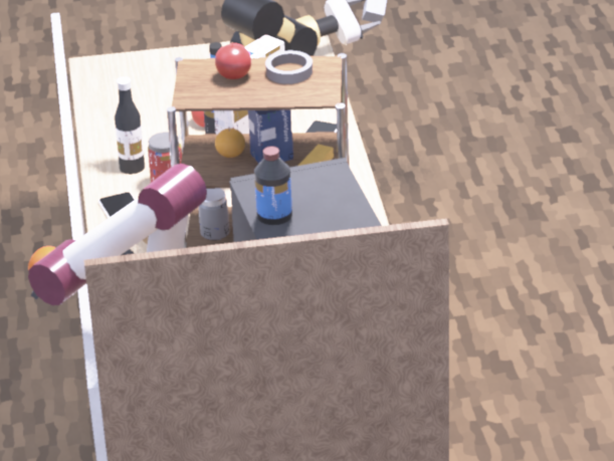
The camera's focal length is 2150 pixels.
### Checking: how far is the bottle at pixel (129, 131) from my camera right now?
approximately 15.9 ft

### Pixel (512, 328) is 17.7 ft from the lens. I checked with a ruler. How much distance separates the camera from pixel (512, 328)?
17.7 ft

